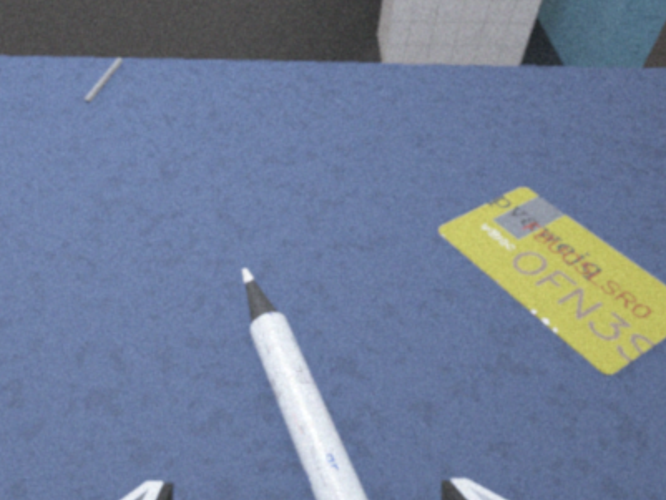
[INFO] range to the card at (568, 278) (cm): 24.9
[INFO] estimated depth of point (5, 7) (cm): 169.7
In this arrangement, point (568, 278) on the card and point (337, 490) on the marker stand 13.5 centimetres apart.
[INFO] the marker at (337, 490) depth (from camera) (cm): 16.7
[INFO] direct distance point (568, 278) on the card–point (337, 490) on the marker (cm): 13.5
